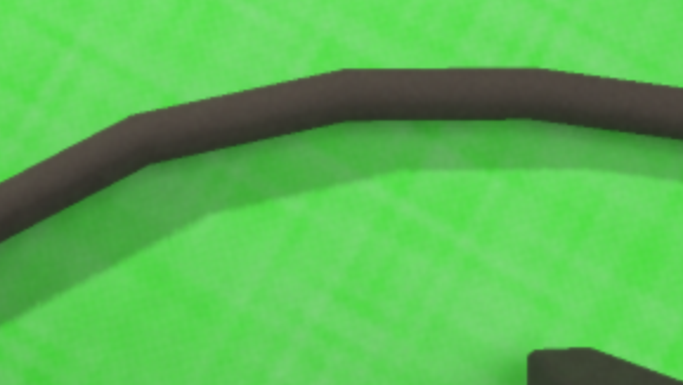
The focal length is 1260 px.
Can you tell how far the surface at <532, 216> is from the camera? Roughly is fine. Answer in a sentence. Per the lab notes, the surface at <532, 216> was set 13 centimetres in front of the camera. The scene depth at the surface at <532, 216> is 13 centimetres.
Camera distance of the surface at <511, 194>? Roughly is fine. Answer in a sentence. The camera sees the surface at <511, 194> at a depth of 13 centimetres.
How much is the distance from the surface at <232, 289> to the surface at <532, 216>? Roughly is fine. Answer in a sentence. Taking depth into account, the surface at <232, 289> and the surface at <532, 216> are 3 centimetres apart.
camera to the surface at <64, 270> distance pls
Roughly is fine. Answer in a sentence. Relative to the camera, the surface at <64, 270> sits at a depth of 12 centimetres.
